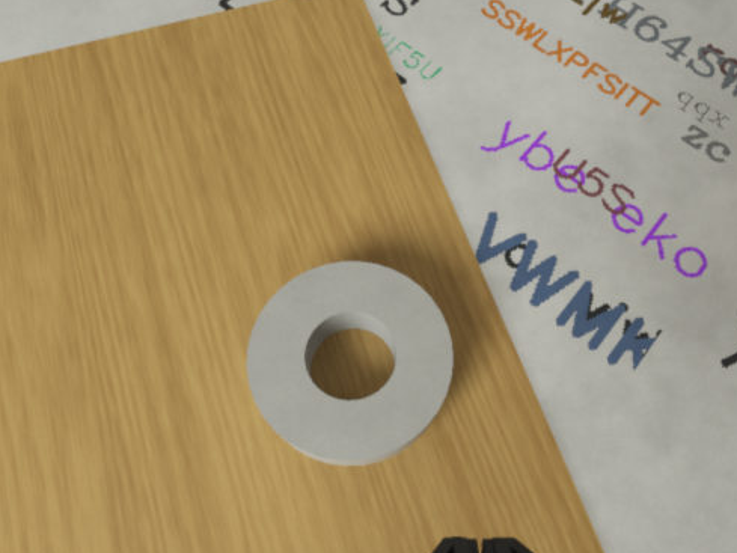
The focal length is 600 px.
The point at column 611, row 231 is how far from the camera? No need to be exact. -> 10 inches.
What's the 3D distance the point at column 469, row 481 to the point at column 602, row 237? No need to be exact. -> 5 inches.
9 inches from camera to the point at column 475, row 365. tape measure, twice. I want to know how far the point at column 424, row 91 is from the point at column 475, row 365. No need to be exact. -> 5 inches.
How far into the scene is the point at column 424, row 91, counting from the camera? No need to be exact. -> 11 inches.
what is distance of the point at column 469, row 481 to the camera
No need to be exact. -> 8 inches.
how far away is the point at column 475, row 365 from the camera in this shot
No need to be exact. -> 9 inches.
